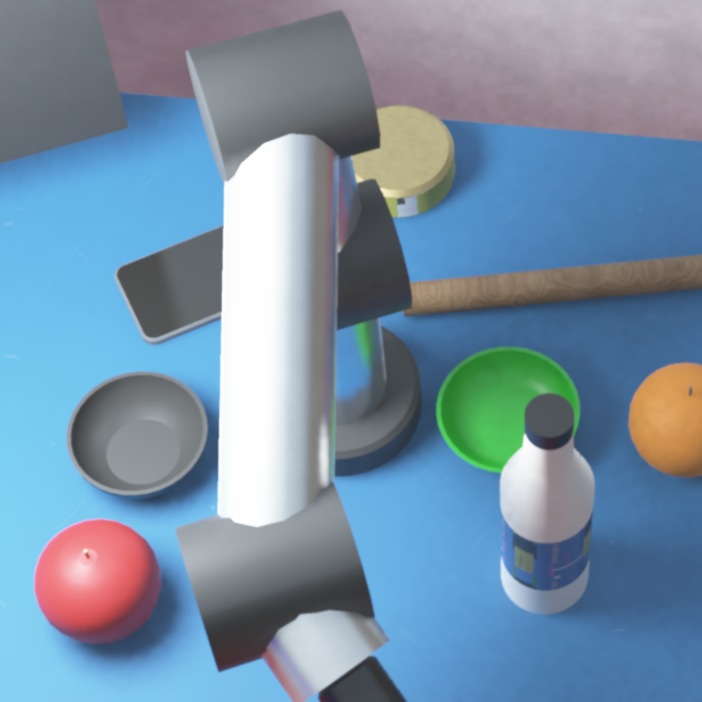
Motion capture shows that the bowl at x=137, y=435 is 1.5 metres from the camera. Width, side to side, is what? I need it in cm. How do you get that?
Distance from the camera = 150.0 cm (given)
Opposite edges: (66, 435), (207, 435)
Size in the image = 207 - 66 = 141 px
Focal length: about 2140 px
Physical size = distance from the camera * size in the image / focal length = 150.0 * 141 / 2140 = 9.9 cm
